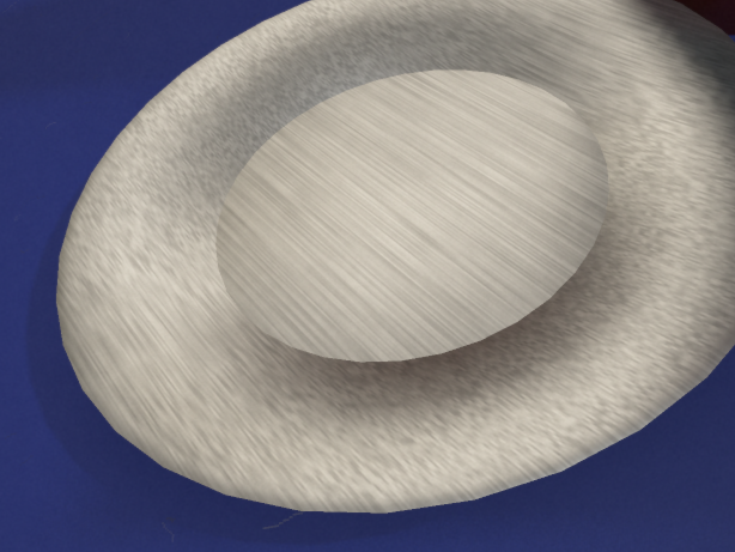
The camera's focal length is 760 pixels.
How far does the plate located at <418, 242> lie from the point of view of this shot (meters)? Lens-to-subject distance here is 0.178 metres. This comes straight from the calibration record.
0.178 metres
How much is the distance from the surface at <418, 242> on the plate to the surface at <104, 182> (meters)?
approx. 0.089 metres
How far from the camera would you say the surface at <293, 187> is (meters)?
approx. 0.201 metres
